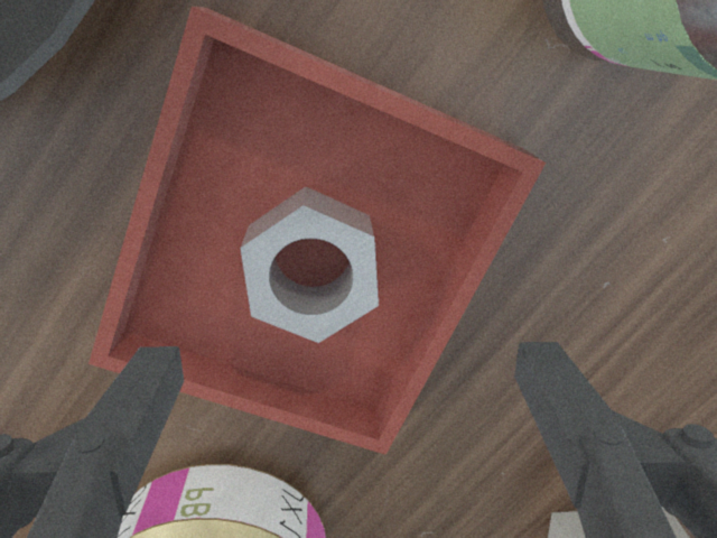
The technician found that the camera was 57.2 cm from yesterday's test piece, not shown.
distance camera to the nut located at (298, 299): 18.3 cm
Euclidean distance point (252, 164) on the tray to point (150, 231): 3.7 cm
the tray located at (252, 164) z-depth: 17.7 cm
